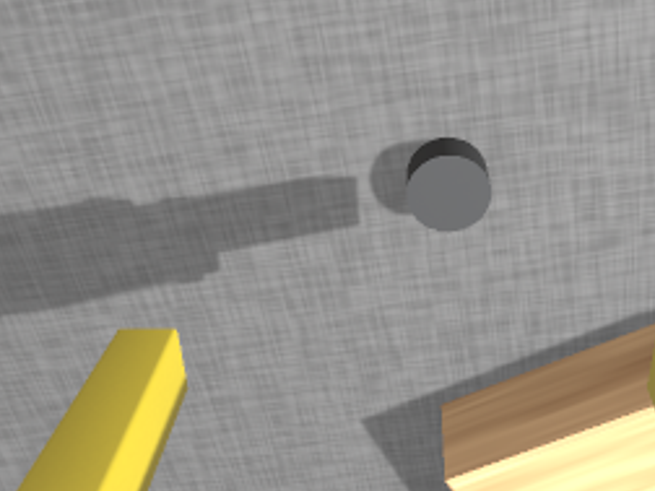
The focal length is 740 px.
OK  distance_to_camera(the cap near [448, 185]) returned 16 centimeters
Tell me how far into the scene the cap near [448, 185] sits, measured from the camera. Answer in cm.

16 cm

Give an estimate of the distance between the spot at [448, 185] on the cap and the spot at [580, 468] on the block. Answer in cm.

7.5 cm

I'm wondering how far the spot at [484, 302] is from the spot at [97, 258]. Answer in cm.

9.6 cm

